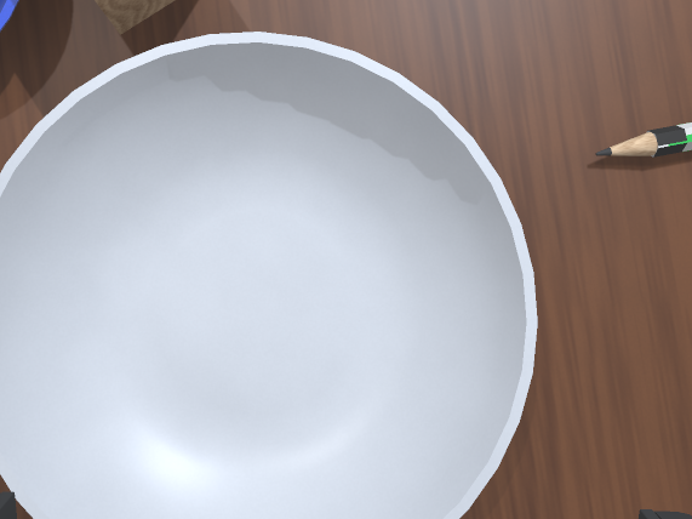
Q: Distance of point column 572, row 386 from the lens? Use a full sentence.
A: The scene depth at point column 572, row 386 is 20.2 cm.
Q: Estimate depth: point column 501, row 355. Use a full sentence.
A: Along the camera's viewing axis, point column 501, row 355 is 17.5 cm out.
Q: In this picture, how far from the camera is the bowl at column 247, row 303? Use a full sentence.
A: Measured from the camera, the bowl at column 247, row 303 is 19.3 cm away.
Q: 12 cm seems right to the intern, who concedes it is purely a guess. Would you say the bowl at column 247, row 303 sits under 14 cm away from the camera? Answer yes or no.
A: no
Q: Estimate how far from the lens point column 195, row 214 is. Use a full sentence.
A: The camera is separated from point column 195, row 214 by 19.3 cm.
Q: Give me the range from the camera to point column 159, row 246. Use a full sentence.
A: The depth of point column 159, row 246 is 19.2 cm.
